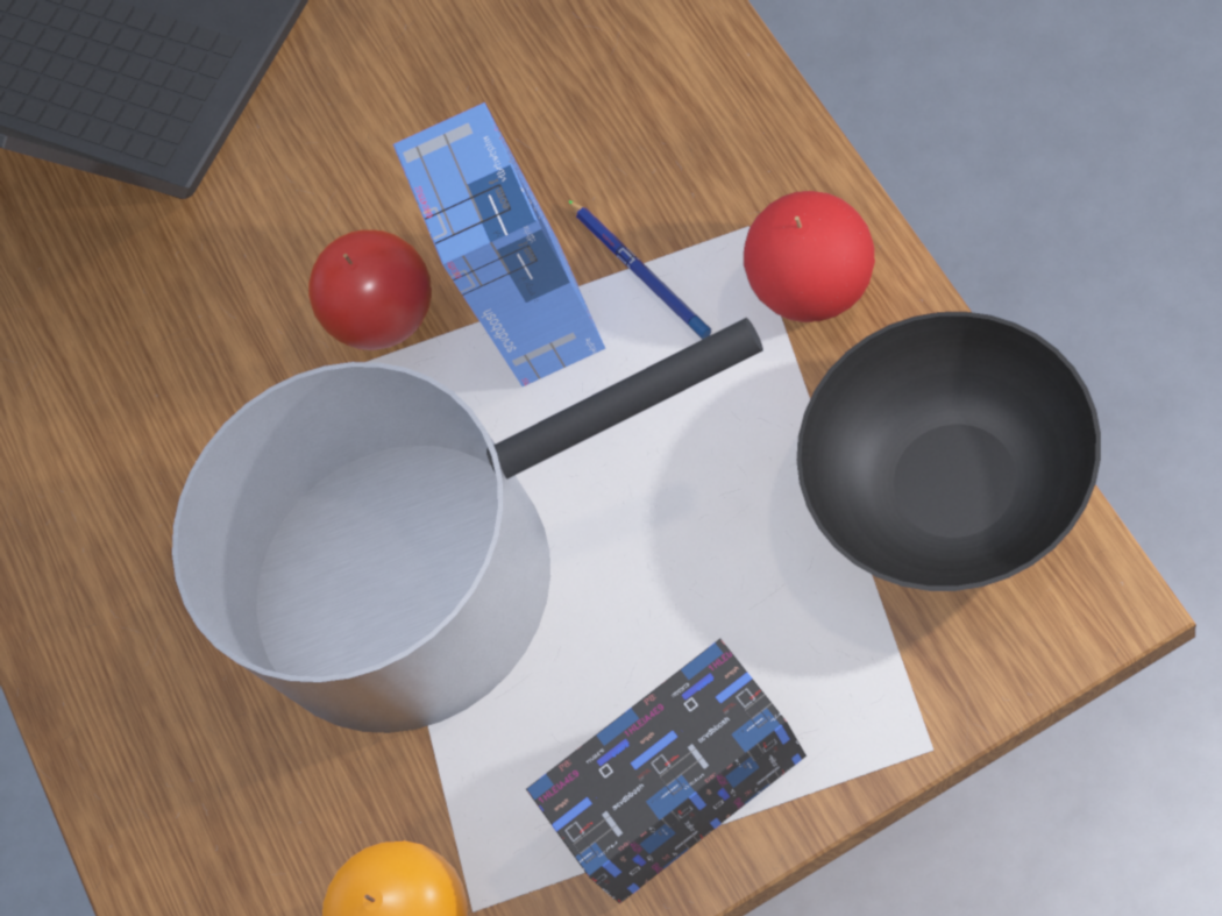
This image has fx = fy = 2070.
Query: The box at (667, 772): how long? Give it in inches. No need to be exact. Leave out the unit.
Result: 5
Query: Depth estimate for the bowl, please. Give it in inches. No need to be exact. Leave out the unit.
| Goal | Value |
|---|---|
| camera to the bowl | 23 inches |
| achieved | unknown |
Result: 51
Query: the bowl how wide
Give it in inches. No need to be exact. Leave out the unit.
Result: 7
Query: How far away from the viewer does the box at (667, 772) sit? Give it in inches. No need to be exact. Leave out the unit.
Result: 46
